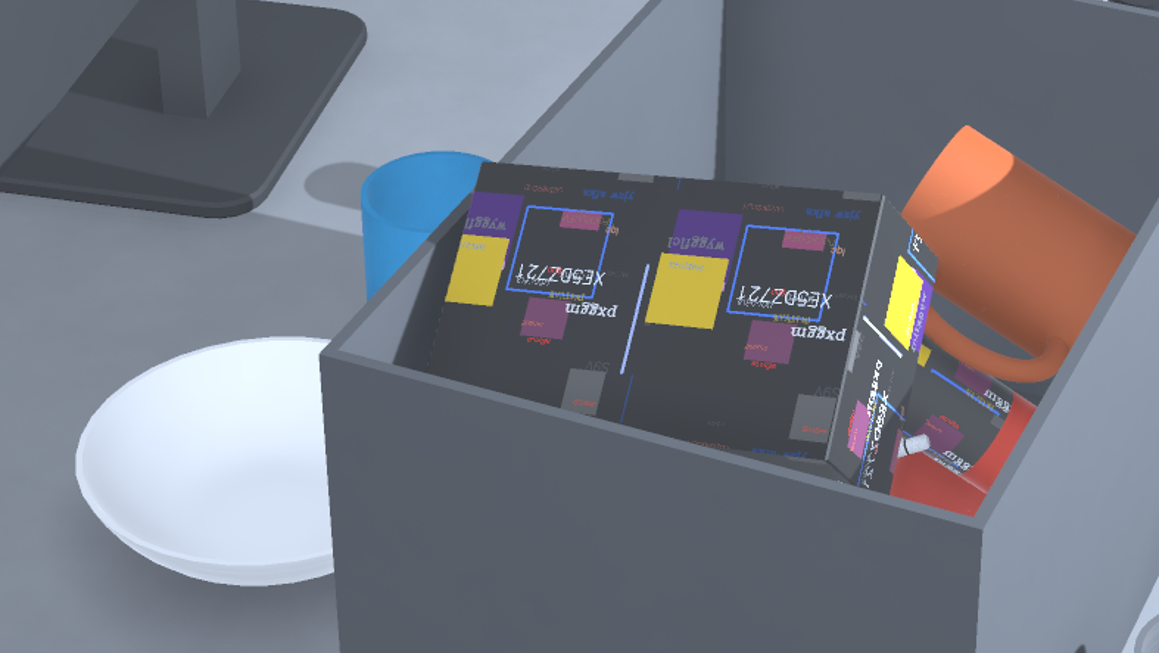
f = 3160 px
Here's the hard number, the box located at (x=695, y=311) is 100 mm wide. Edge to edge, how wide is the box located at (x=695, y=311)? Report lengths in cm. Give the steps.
Actual span ≈ 10.0 cm, as given
So the width is 10.0 cm.
